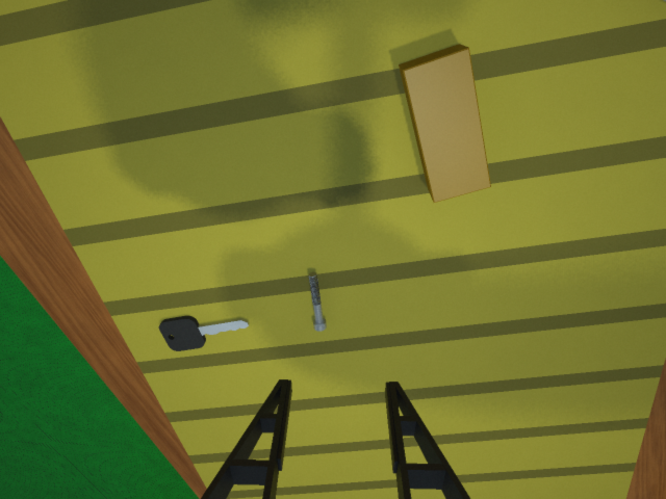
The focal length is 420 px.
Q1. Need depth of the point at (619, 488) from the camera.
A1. Approximately 328mm.

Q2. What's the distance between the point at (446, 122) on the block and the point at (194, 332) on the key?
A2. That's roughly 188mm.

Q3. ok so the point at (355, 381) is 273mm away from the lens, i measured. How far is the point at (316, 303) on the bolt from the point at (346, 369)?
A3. I get 59mm.

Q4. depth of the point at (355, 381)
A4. That's 273mm.

